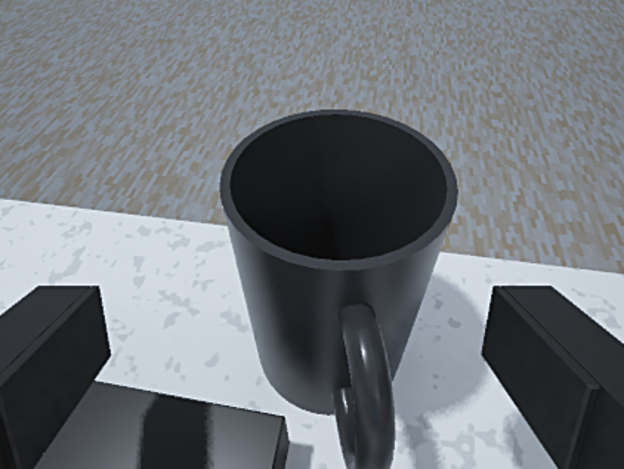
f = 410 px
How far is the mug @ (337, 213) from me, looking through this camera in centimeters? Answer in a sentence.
Seen from the camera, the mug @ (337, 213) lies at a depth of 18 cm.
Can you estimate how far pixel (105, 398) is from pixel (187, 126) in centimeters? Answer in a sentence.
Between pixel (187, 126) and pixel (105, 398), the distance is 179.5 cm.
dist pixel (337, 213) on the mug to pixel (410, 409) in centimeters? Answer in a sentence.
A straight line from pixel (337, 213) on the mug to pixel (410, 409) would be 9.1 cm long.
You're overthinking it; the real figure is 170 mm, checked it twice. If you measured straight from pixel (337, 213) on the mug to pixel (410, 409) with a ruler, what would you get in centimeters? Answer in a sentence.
Taking depth into account, pixel (337, 213) on the mug and pixel (410, 409) are 17 cm apart.
